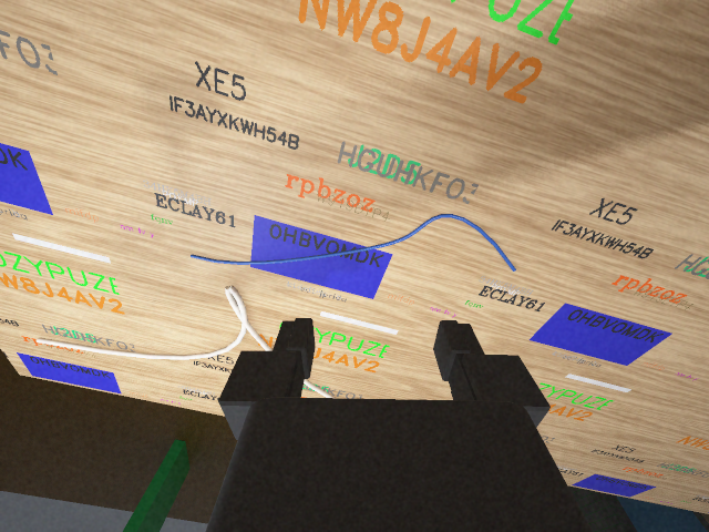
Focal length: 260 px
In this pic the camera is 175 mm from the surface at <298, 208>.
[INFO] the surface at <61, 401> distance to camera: 1437 mm.
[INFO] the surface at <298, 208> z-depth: 175 mm.
